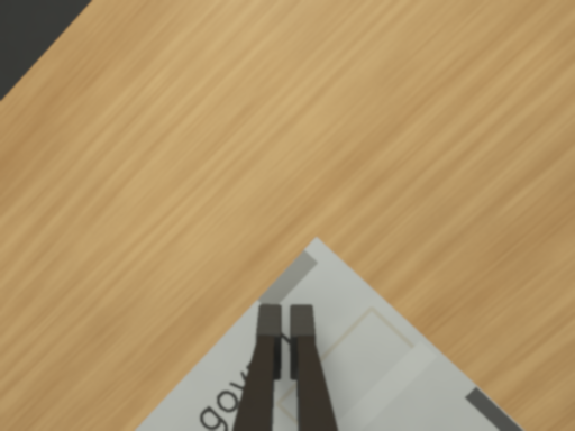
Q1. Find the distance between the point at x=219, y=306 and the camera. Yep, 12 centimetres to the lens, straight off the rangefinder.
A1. It's 12 centimetres, as stated.

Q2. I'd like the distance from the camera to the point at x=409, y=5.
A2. The camera is 11.1 centimetres from the point at x=409, y=5.

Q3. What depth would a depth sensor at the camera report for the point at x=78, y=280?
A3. The depth is 12.5 centimetres.

